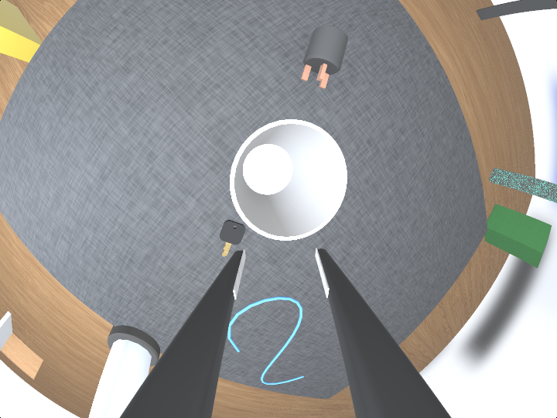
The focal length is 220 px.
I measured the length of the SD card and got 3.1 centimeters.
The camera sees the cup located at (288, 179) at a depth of 23.4 centimeters.
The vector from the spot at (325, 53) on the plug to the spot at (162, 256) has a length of 28.1 centimeters.
